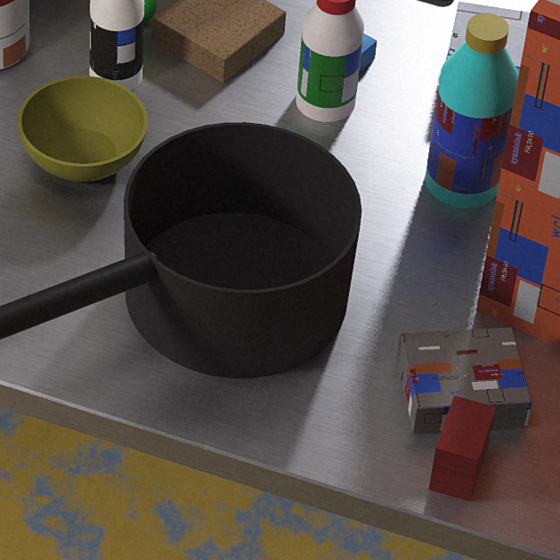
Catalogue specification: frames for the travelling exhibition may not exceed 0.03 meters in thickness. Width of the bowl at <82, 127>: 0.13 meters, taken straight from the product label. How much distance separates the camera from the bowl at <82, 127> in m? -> 2.55 meters
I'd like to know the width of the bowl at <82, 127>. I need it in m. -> 0.13 meters
